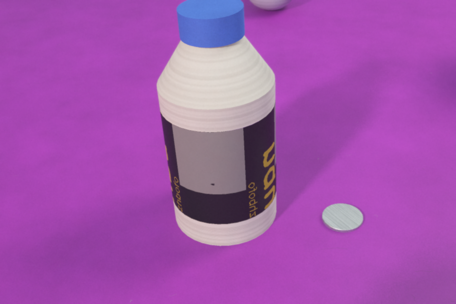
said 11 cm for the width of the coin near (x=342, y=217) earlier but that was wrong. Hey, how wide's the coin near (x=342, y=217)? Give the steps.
Distance from the camera ≈ 29.9 cm
Edge pixels: (322, 215), (362, 220)
Span in pixels = √((362 - 322)² + (220 - 215)²) = 40 px
Focal length ≈ 550 px
Actual span = distance from the camera × span in pixels / focal length = 29.9 × 40 / 550 = 2.2 cm
